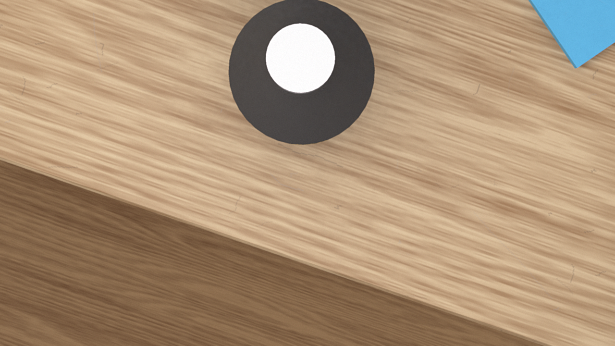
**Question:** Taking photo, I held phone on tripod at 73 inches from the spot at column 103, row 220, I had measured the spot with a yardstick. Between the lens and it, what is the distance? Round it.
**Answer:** 73 inches

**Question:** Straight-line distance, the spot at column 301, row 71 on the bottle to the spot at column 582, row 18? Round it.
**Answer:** 14 inches

